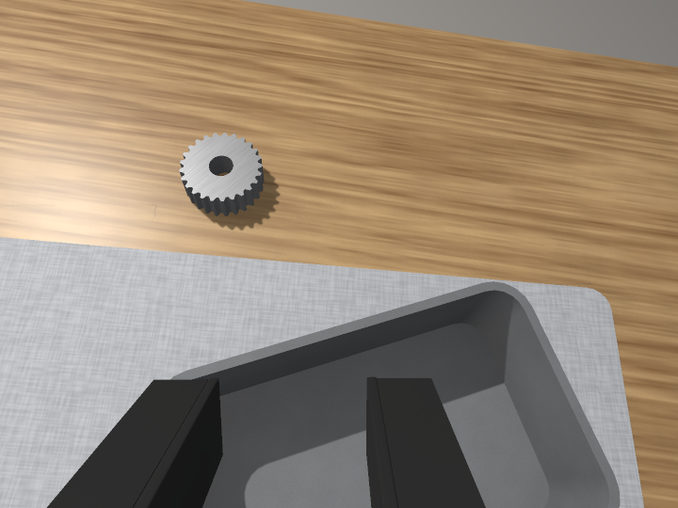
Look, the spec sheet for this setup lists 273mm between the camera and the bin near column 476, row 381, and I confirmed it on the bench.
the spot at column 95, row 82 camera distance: 341mm
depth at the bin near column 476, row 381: 273mm
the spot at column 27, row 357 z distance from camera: 264mm
